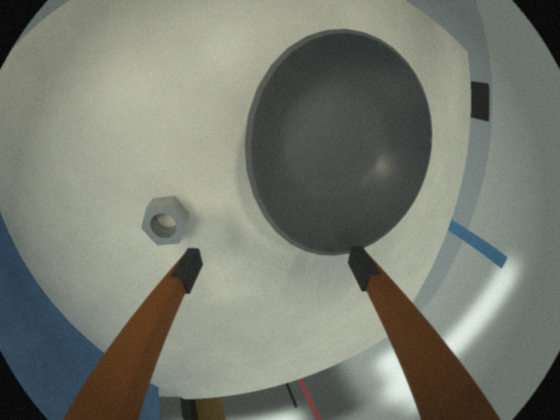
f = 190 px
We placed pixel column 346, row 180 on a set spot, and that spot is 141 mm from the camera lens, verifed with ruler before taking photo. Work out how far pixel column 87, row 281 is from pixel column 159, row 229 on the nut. 115 mm.
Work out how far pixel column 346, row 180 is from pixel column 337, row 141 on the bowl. 31 mm.
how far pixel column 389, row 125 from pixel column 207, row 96 127 mm.
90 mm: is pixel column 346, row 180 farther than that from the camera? Yes.
